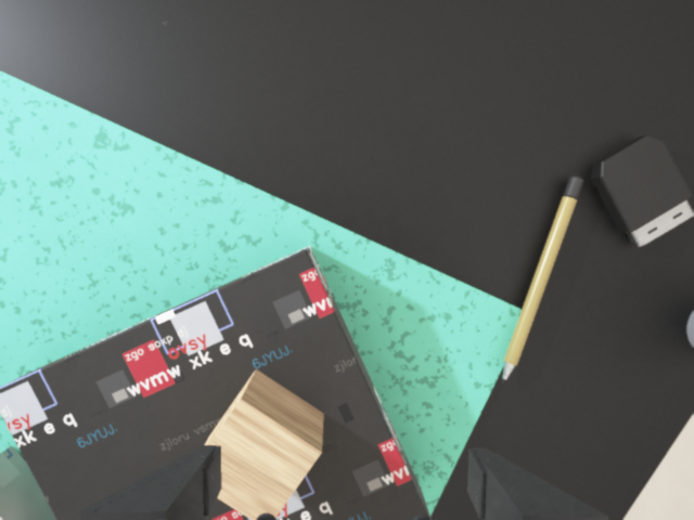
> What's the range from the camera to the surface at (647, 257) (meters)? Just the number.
0.258
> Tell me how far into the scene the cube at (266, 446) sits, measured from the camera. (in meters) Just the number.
0.181
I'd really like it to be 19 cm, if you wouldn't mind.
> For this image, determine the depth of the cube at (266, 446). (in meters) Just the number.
0.181
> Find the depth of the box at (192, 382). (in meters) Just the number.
0.216
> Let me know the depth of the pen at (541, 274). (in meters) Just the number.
0.248
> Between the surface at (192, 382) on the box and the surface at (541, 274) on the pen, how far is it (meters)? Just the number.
0.18
